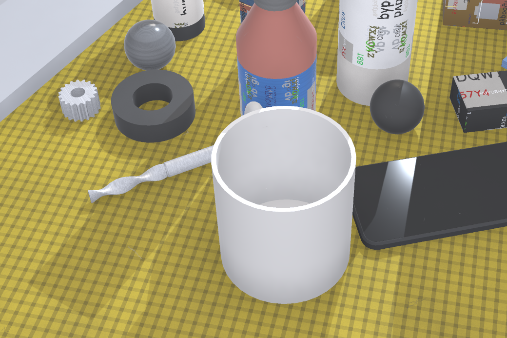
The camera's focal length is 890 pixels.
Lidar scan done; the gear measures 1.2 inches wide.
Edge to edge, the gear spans 1.2 inches.
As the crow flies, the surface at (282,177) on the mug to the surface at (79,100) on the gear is 7.3 inches.
